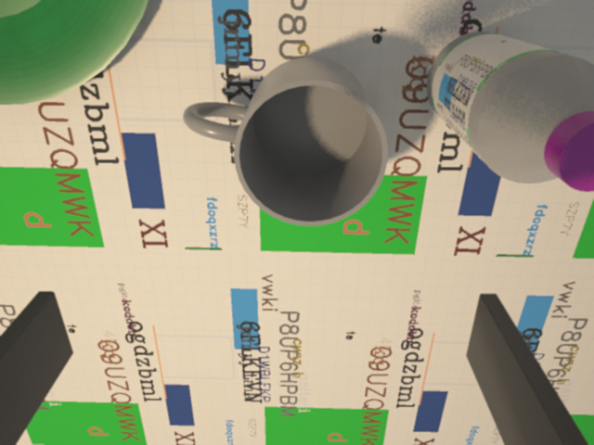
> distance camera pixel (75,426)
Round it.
49 cm
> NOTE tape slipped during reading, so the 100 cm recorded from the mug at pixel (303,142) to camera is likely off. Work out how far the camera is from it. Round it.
33 cm
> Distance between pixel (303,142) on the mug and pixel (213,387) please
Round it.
27 cm
